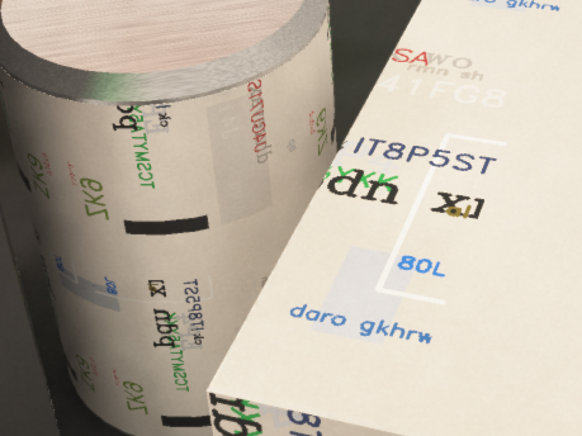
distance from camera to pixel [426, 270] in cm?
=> About 22.9 centimeters.
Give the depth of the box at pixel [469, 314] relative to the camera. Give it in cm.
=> About 22 centimeters.
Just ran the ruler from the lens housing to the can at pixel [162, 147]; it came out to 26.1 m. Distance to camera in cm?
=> About 26.1 centimeters, going by the photo. Is 26.1 m a typo?
